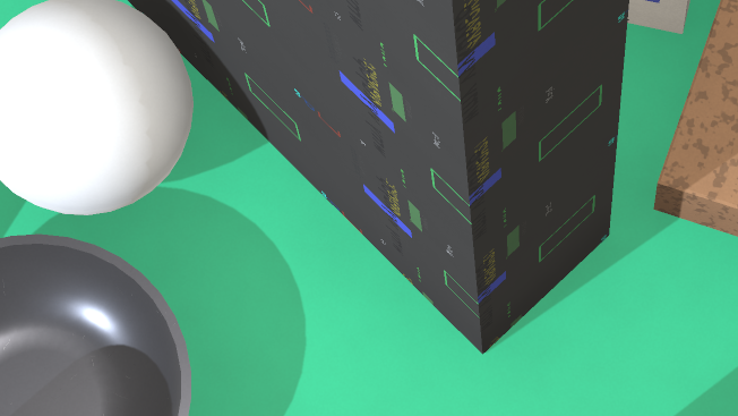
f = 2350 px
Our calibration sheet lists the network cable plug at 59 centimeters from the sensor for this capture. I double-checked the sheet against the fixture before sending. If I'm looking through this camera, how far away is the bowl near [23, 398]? 72.3 centimeters
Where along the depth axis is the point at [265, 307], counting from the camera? 73.1 centimeters
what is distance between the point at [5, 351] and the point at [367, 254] 11.4 centimeters
